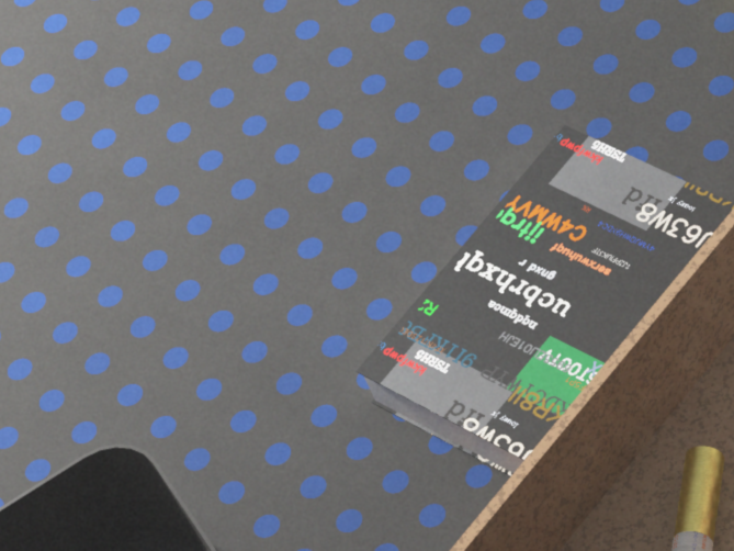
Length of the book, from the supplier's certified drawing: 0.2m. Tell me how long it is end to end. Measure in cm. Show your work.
Actual span = 20.0 cm (given)
No estimate is needed, so the answer is 20.0 cm.
